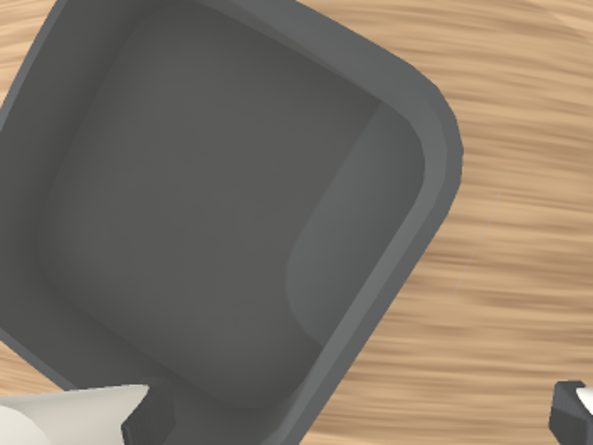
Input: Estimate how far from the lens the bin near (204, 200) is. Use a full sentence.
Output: The bin near (204, 200) has a depth from the camera of 27 centimeters.
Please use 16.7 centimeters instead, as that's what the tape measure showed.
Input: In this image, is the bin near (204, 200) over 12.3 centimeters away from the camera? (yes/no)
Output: Yes.
